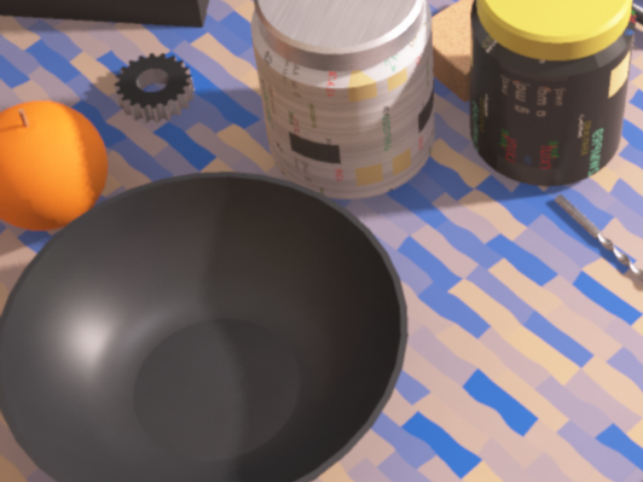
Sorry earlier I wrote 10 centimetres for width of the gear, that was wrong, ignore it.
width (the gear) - 3.8 centimetres
